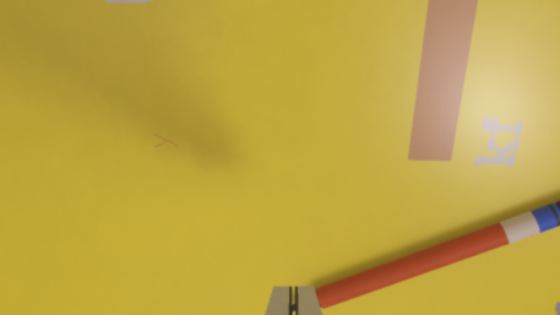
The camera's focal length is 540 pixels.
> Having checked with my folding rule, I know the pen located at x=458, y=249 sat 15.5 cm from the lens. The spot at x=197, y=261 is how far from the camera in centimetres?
16.6
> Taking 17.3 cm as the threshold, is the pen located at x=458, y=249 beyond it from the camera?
no
